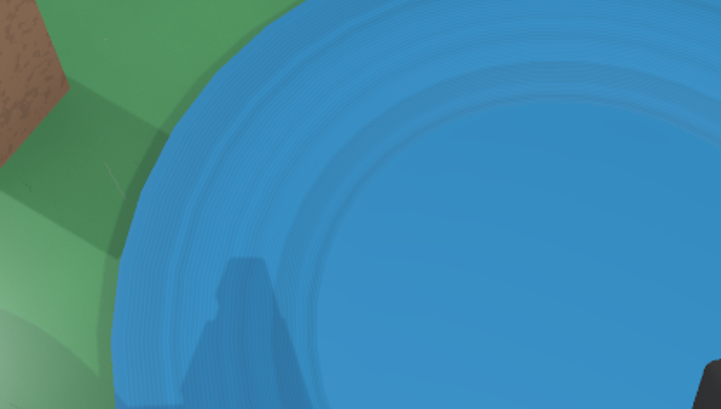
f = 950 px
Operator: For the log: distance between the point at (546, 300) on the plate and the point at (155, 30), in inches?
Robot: roughly 5.8 inches
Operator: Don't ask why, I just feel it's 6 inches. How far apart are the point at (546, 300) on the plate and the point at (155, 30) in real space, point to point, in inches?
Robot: roughly 5.8 inches
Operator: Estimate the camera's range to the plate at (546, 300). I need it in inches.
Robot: roughly 10.3 inches
